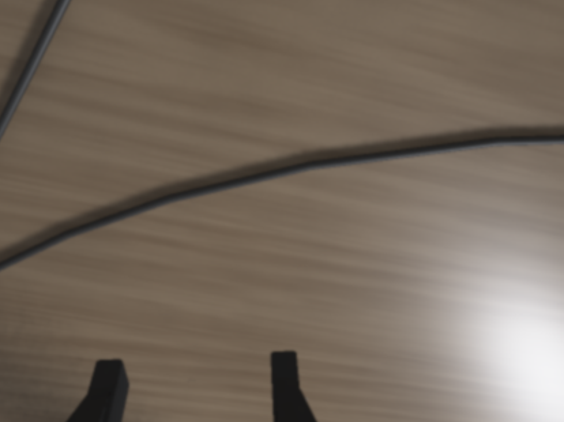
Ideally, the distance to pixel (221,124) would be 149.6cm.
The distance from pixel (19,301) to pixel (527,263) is 22cm.
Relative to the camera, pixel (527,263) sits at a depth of 22.7cm.
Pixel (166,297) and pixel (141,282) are 1.3cm apart.
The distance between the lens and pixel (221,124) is 19cm.
